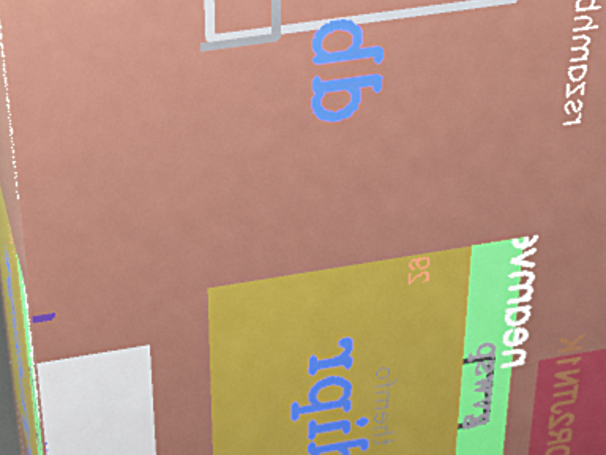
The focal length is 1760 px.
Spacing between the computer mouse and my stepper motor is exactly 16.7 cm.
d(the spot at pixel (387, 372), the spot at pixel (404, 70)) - 5.1 cm.
